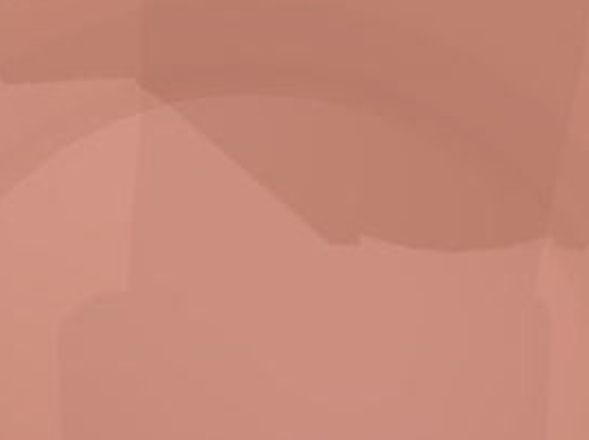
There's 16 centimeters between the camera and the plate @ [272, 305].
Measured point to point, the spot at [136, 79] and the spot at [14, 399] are 6 centimeters apart.
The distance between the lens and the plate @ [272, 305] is 16 centimeters.
